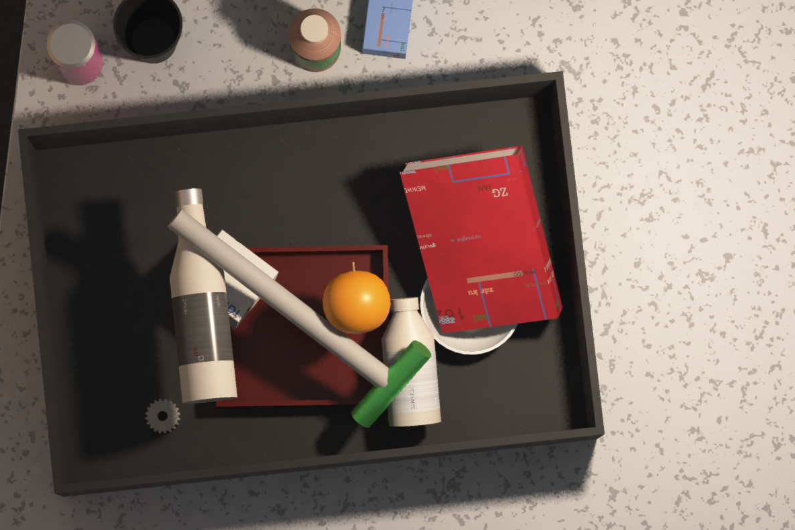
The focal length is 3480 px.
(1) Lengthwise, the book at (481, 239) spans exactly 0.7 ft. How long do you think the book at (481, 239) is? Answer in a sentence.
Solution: The span of the book at (481, 239) along its longest direction is 0.7 ft.
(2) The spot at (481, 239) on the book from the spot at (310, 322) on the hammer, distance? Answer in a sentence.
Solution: In the real scene, the spot at (481, 239) on the book and the spot at (310, 322) on the hammer are separated by 0.7 ft, point to point.
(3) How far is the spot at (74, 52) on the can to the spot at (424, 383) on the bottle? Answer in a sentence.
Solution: From the spot at (74, 52) on the can to the spot at (424, 383) on the bottle it is 1.8 ft.
